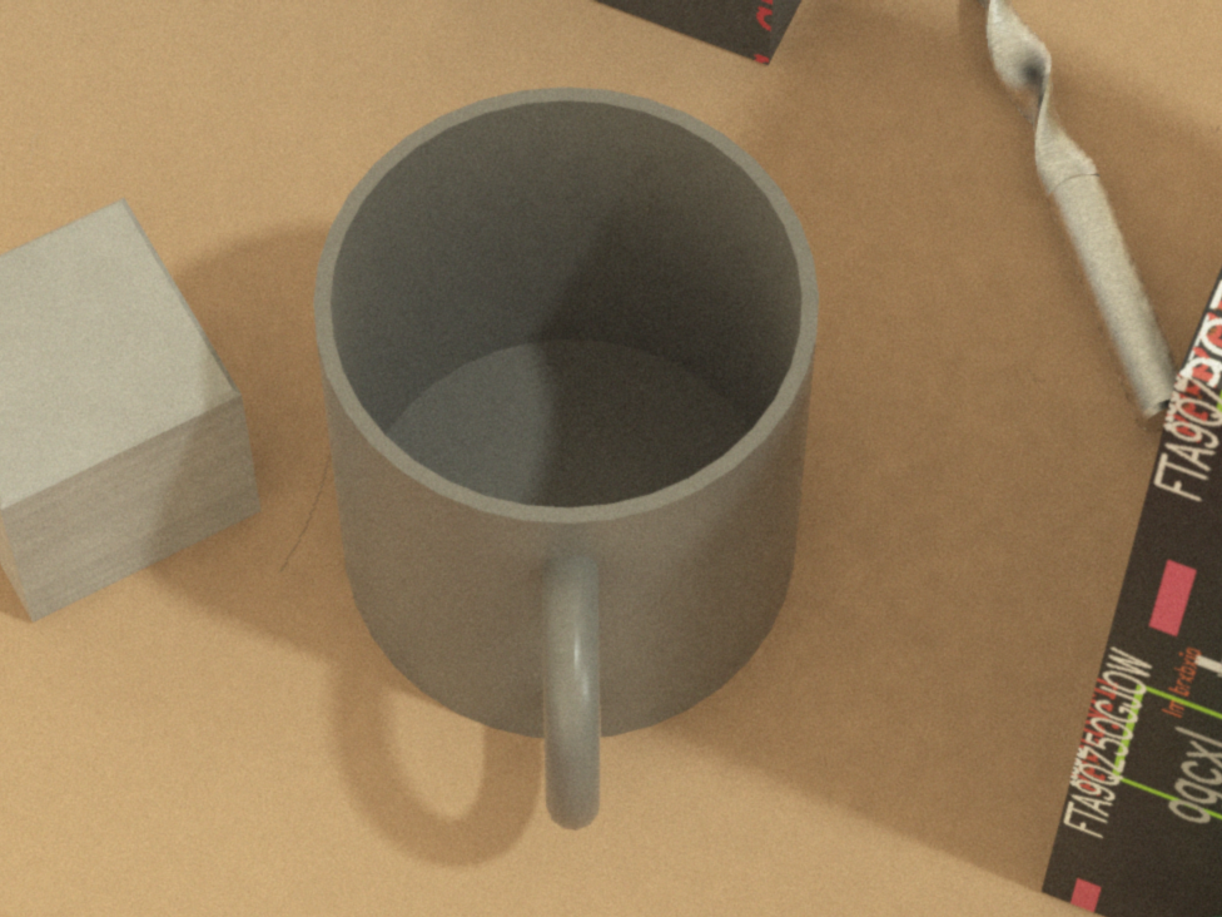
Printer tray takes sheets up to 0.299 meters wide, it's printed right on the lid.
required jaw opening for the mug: 0.088 meters
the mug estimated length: 0.127 meters
